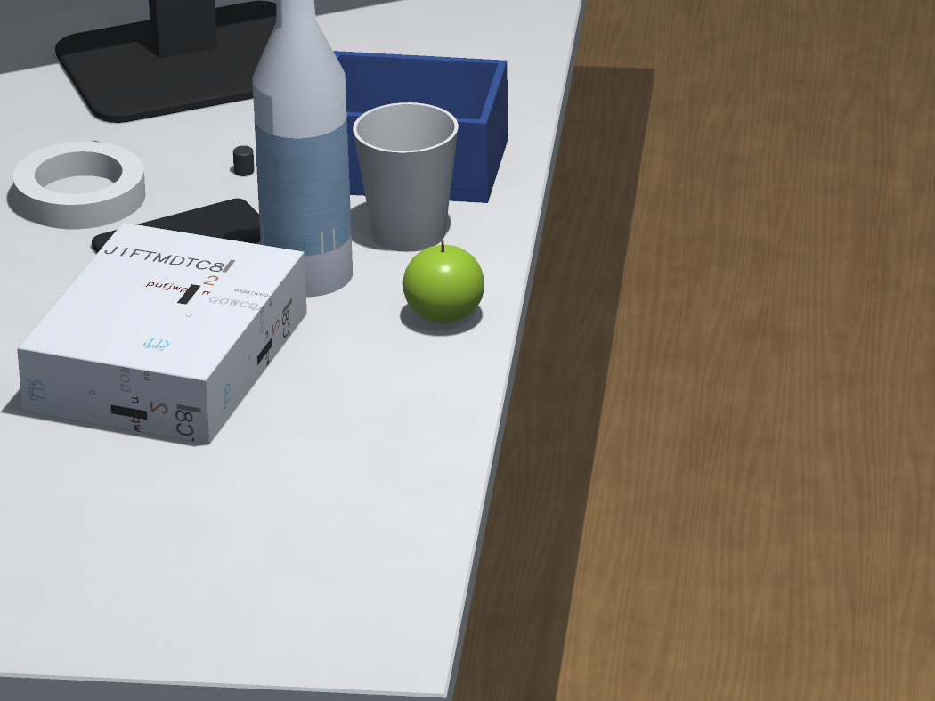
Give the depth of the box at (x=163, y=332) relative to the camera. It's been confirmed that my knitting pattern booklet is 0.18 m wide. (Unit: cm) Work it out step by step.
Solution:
True size ≈ 18.9 cm
Edges: (49, 311), (278, 351)
Apparent size = √((278 - 49)² + (351 - 311)²) = 232 px
Focal length ≈ 4480 px
Depth = focal length × true size / apparent size = 4480 × 18.9 / 232 = 365.0 cm
